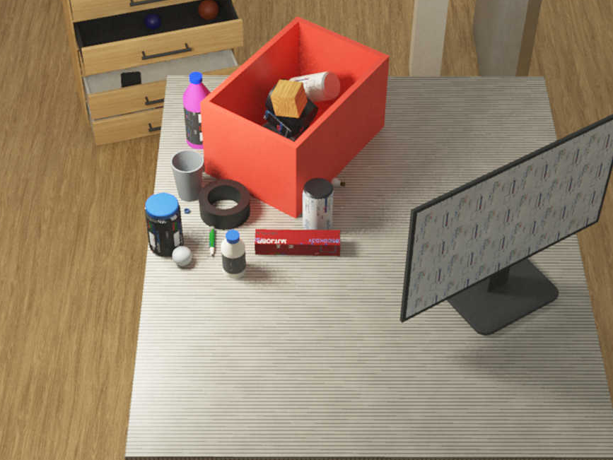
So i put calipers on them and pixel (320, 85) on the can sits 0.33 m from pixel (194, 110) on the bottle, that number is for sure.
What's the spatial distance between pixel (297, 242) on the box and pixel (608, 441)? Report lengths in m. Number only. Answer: 0.86
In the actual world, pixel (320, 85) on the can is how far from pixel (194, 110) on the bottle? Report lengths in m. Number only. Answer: 0.33
